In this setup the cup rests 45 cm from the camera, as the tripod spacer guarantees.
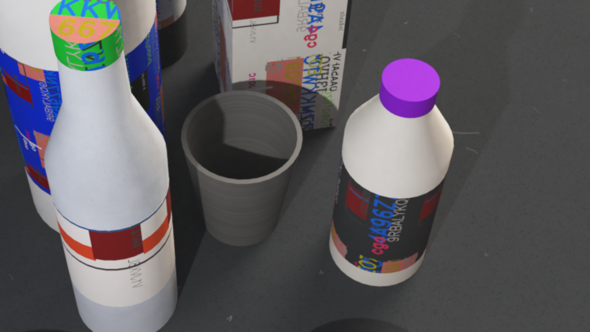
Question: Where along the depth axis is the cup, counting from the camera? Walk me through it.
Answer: Distance from the camera ≈ 45.0 cm (your figure)
So the depth is 45.0 cm.
